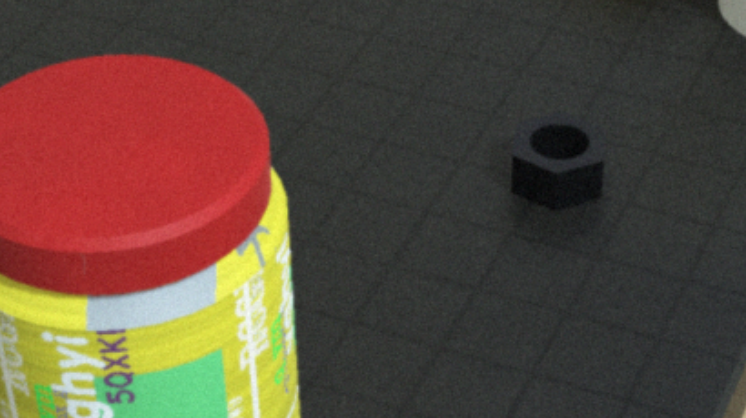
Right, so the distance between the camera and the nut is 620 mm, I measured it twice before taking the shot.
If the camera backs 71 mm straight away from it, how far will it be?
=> 691 mm.
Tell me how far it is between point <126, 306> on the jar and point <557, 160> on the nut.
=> 218 mm.
